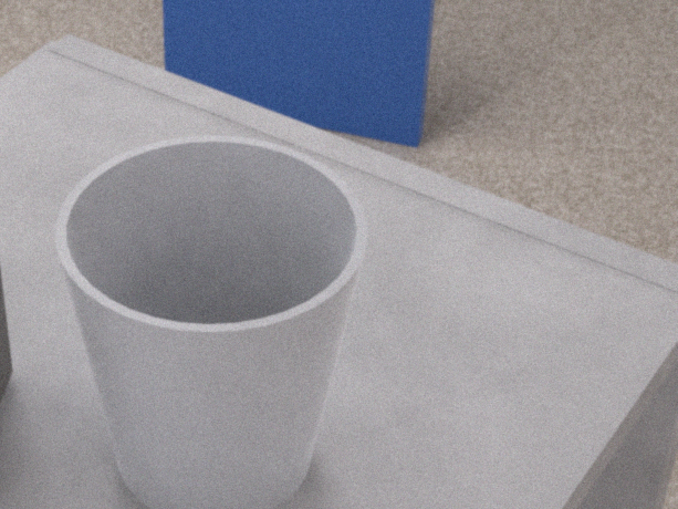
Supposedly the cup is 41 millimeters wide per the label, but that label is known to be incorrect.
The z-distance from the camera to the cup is 516 millimeters.
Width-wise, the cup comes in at 77 millimeters.
